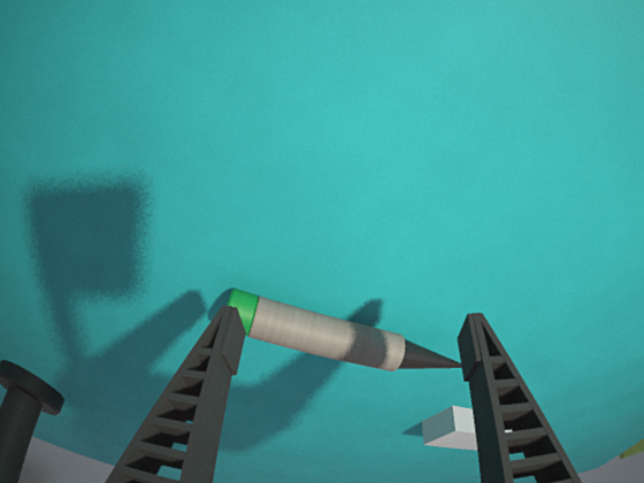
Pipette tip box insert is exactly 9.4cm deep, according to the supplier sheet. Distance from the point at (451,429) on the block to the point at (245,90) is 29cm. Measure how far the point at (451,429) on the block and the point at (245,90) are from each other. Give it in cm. 29cm
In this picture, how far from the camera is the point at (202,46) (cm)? 11.2cm
